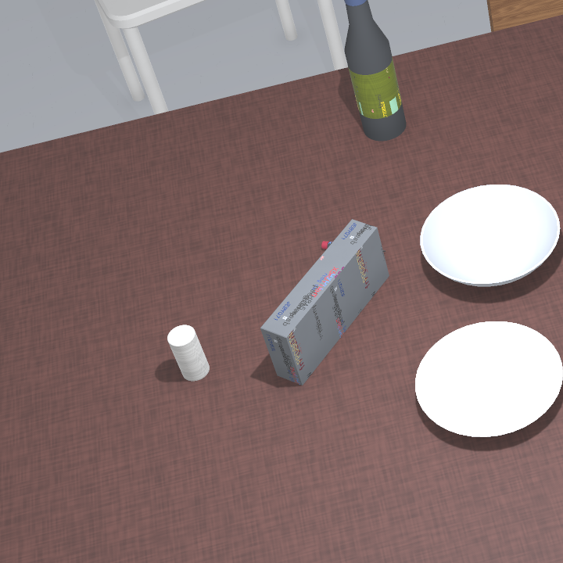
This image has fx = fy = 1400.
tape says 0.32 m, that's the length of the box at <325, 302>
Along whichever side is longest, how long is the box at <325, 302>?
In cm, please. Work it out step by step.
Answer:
True size = 32.0 cm, as given
So the length is 32.0 cm.
